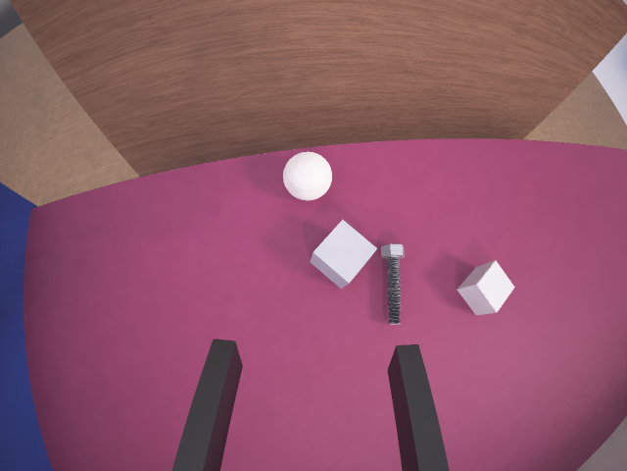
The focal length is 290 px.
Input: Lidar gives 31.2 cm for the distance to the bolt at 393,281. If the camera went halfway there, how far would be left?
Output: 15.6 cm.
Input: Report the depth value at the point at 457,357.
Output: 30.5 cm.
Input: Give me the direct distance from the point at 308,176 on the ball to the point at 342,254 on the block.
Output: 9 cm.
